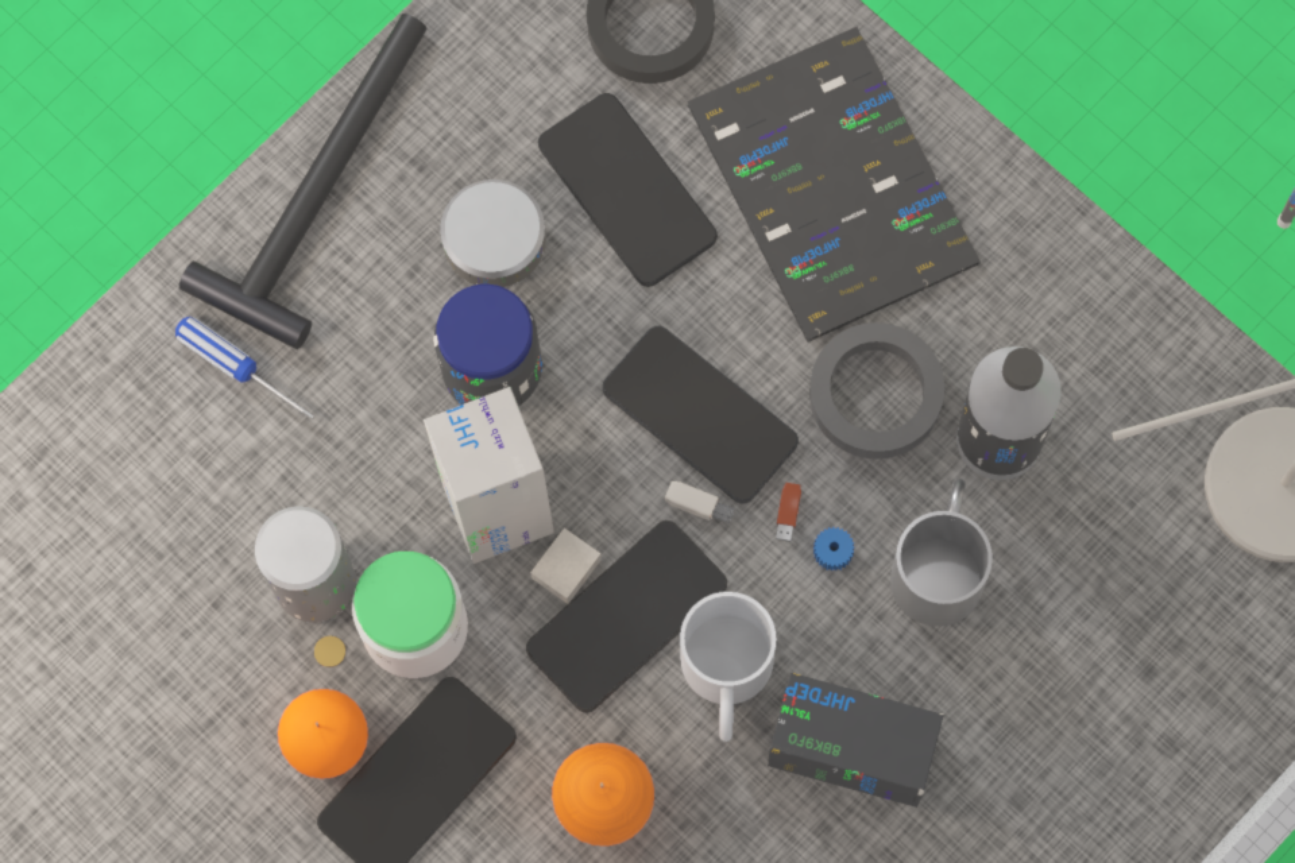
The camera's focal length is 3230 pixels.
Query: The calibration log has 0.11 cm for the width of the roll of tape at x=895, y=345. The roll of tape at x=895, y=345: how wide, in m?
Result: About 0.11 m, going by the photo. Is 0.11 cm a typo?
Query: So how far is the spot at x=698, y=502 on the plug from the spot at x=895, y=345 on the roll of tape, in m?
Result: 0.2 m
